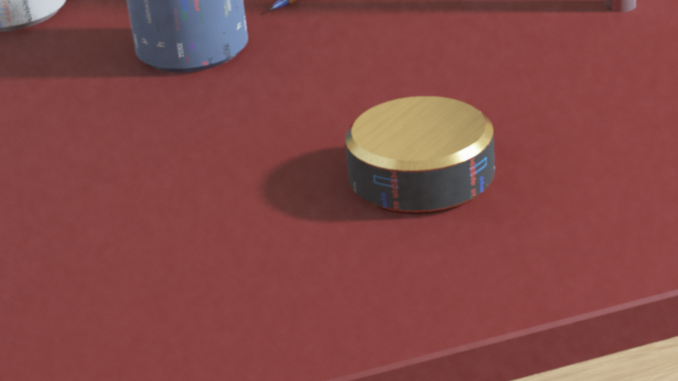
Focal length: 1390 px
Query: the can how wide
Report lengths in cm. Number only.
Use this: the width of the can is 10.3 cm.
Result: 10.3
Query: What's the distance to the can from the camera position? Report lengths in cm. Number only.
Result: 95.9
